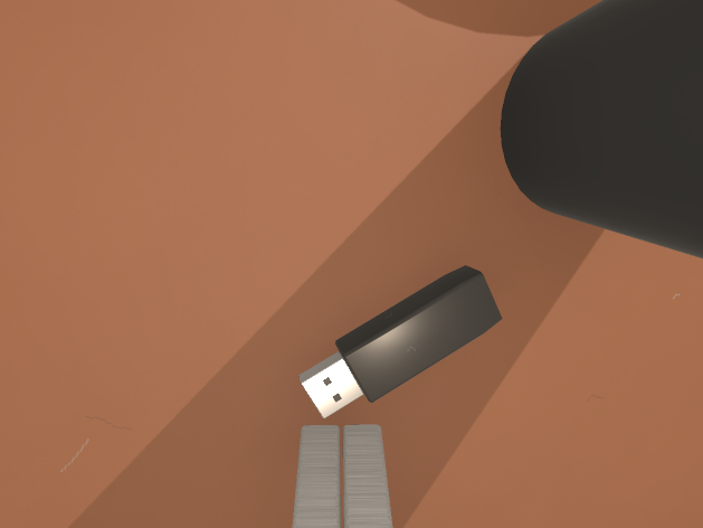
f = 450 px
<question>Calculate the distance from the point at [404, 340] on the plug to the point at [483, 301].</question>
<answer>From the point at [404, 340] on the plug to the point at [483, 301] it is 23 mm.</answer>
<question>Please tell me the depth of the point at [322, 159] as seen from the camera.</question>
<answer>Along the camera's viewing axis, the point at [322, 159] is 106 mm out.</answer>
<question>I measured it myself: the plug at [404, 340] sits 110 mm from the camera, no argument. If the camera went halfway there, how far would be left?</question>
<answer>It works out to 55 mm.</answer>
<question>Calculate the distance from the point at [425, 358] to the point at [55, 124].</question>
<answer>The vector from the point at [425, 358] to the point at [55, 124] has a length of 97 mm.</answer>
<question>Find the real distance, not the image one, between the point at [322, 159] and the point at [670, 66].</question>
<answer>Straight-line distance, the point at [322, 159] to the point at [670, 66]: 66 mm.</answer>
